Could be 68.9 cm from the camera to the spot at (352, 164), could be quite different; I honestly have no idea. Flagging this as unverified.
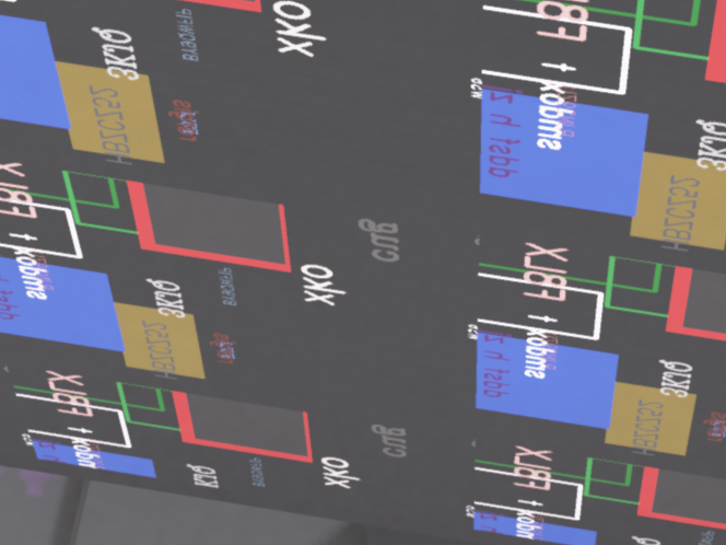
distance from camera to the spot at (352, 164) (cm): 59.8
